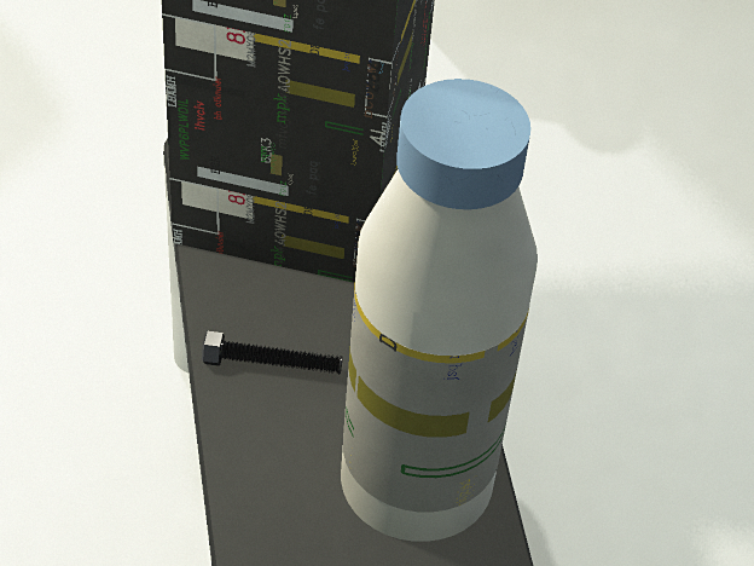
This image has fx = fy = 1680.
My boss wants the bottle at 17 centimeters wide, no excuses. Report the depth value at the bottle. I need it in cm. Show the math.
Actual size ≈ 4.3 cm
Edges: (355, 294), (524, 326)
Apparent size = sqrt((524 - 355)^2 + (326 - 294)^2) = 172 px
Depth = focal length * actual size / apparent size = 1680 * 4.3 / 172 = 42.0 cm
